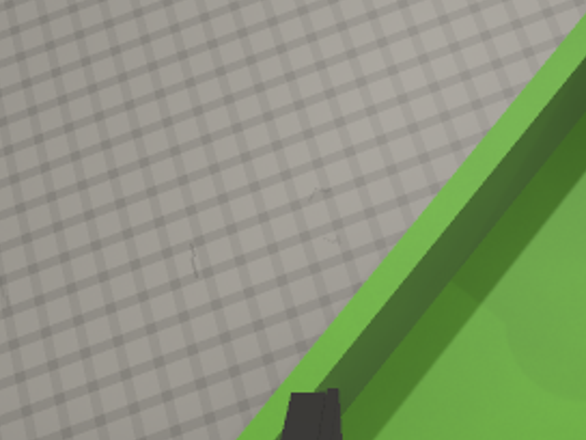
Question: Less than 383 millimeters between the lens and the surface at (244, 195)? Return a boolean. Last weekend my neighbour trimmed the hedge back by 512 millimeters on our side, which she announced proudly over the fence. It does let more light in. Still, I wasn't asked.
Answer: true

